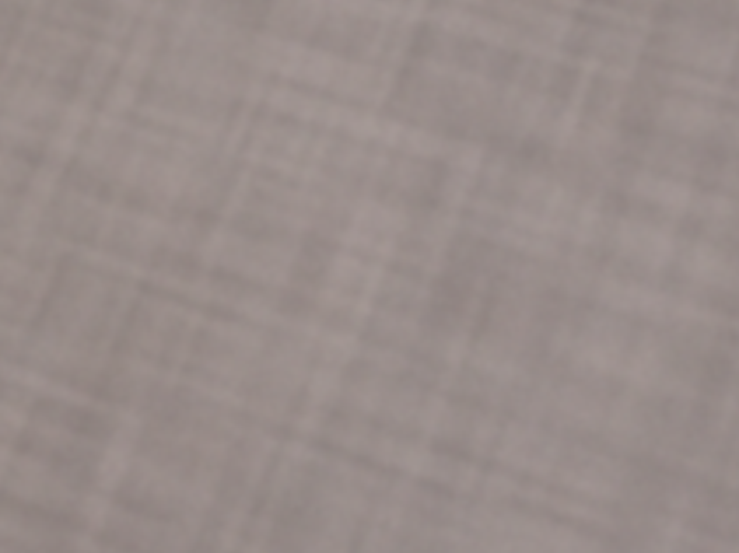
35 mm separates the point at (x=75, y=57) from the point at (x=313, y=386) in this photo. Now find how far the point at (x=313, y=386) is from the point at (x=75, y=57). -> 35 mm.
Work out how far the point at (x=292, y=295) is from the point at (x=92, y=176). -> 20 mm.
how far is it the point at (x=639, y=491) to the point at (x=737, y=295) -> 16 mm.
